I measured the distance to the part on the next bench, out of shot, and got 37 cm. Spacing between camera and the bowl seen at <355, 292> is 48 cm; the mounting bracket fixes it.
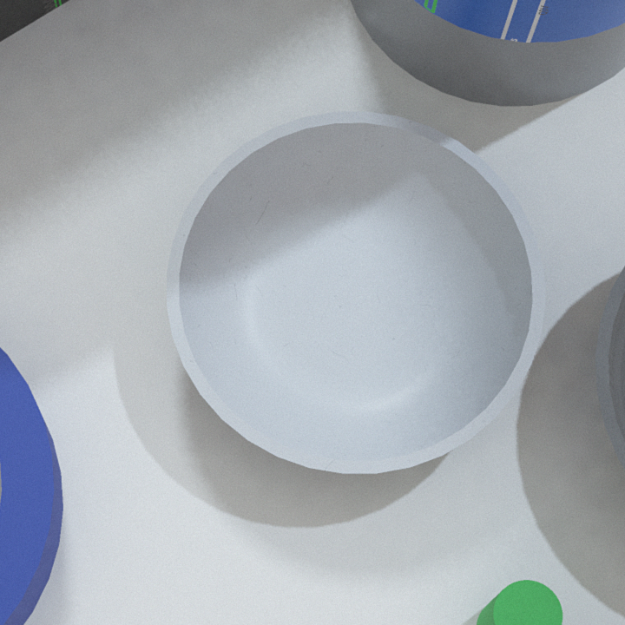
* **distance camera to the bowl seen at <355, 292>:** 48 cm
